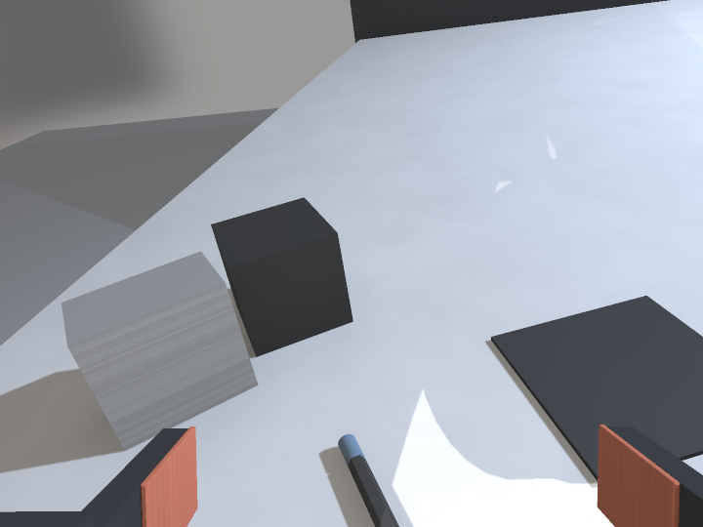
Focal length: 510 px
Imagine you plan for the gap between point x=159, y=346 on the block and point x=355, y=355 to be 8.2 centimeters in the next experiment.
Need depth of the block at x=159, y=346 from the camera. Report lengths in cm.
21.3

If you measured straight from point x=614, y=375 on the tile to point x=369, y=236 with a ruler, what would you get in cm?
18.9

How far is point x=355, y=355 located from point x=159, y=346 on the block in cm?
9.4

